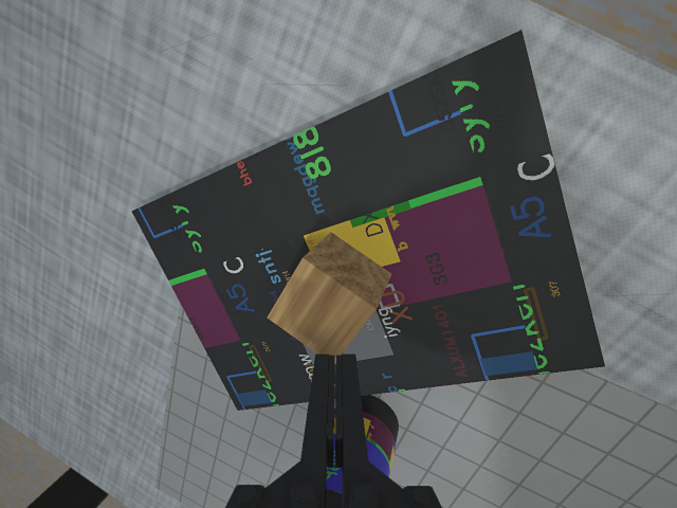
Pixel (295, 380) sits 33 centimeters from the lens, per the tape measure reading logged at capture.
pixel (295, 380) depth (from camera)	33 centimeters
